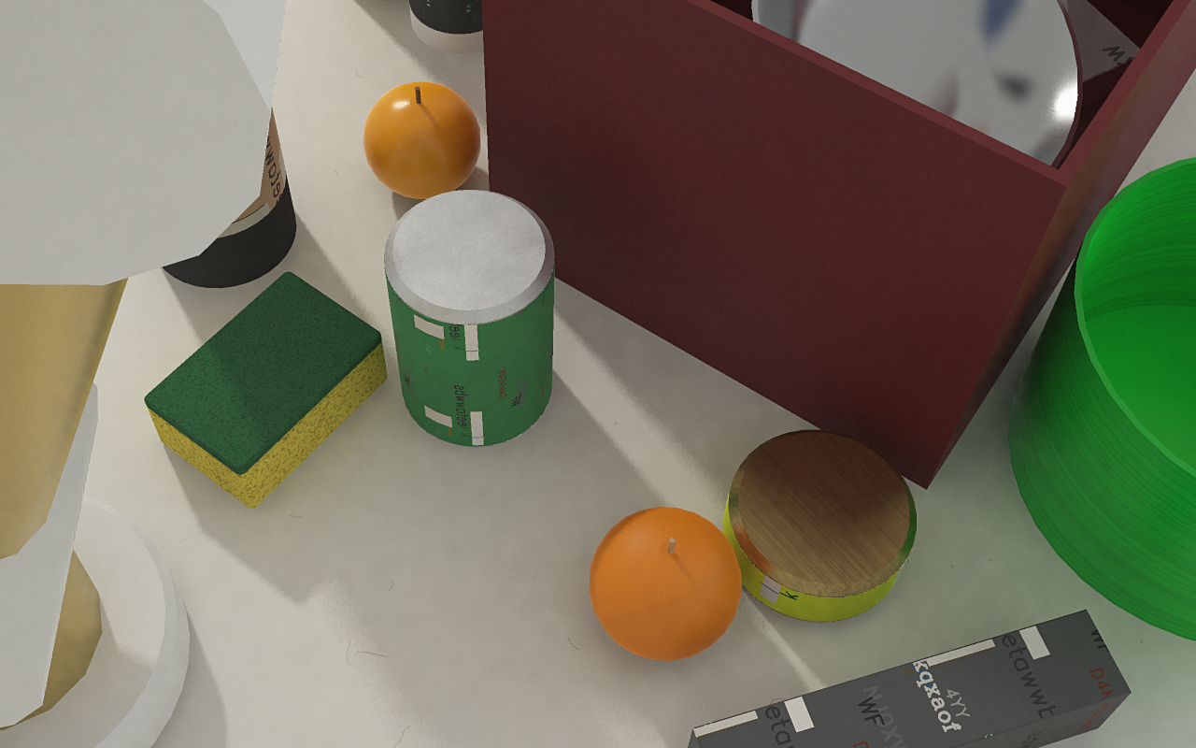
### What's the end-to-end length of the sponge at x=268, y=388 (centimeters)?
10.1 cm end to end.

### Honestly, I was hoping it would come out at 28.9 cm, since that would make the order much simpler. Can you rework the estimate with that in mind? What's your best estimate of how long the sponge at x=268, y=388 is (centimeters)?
Estimated 10.1 cm.

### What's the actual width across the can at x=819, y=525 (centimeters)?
Around 8.3 cm across.

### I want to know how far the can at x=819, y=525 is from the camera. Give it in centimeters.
It's 64.3 cm away.

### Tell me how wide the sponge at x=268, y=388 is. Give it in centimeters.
Around 7.1 cm across.

